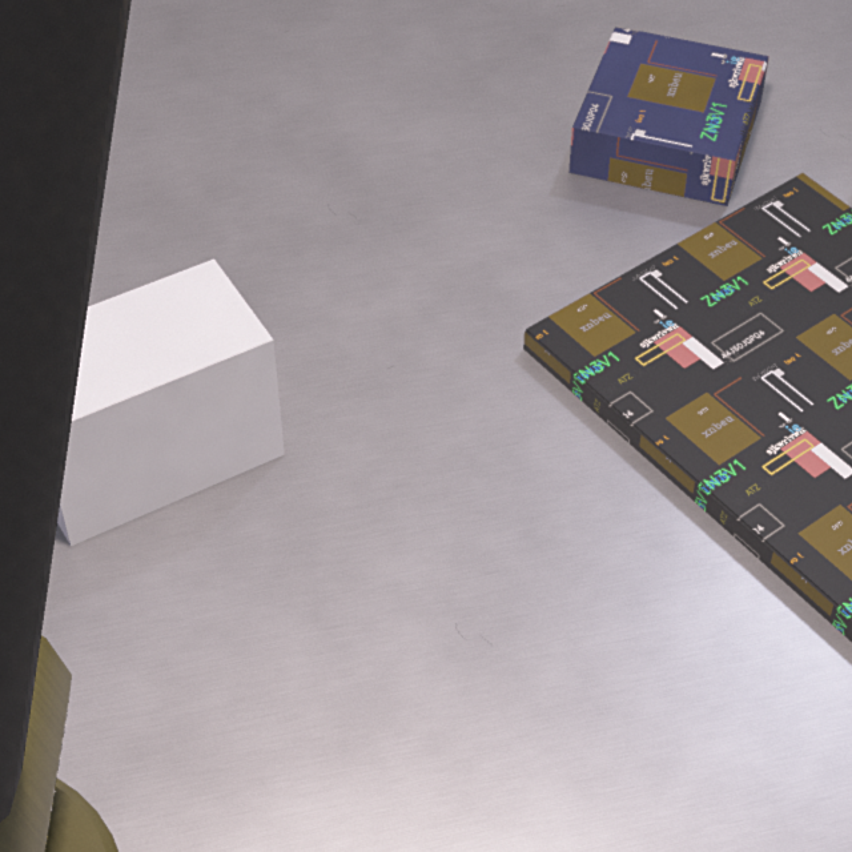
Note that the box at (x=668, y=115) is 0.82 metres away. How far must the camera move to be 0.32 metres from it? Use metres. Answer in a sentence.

It works out to 0.5 metres.

